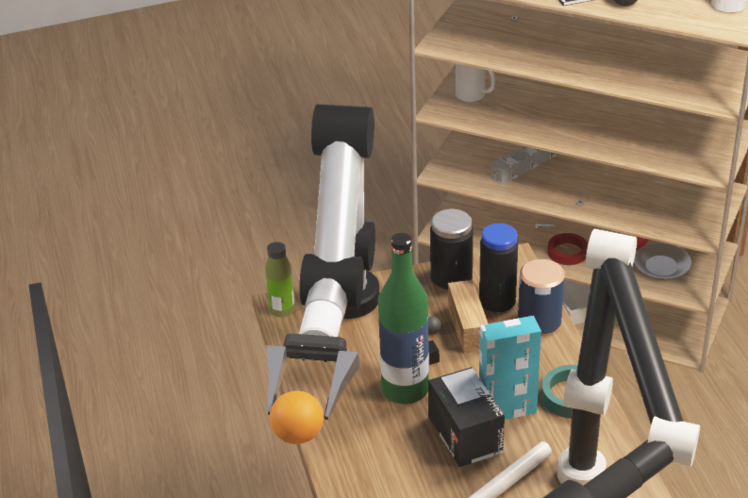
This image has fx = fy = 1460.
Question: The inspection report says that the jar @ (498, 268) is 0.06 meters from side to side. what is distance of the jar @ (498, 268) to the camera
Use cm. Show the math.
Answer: Physical size ≈ 6.0 cm (given)
Edges: (480, 267), (516, 268)
Apparent size = sqrt((516 - 480)^2 + (268 - 267)^2) = 36 px
Depth = focal length * physical size / apparent size = 1460 * 6.0 / 36 = 243.3 cm
